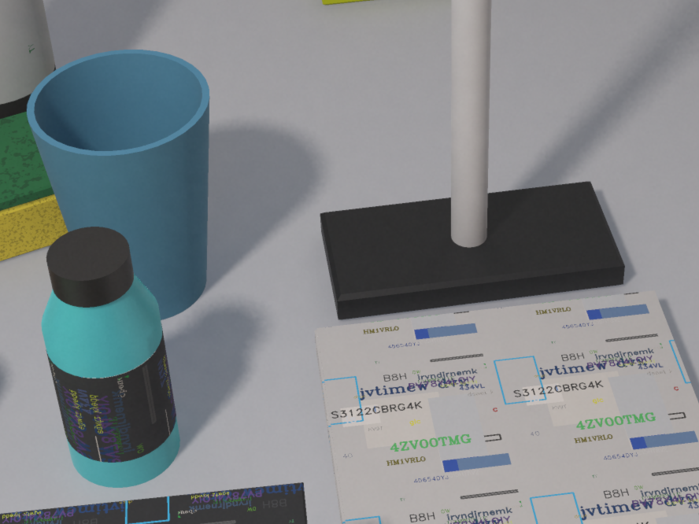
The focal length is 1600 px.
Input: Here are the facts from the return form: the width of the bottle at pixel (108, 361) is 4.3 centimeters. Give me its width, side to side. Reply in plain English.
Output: 4.3 centimeters wide.
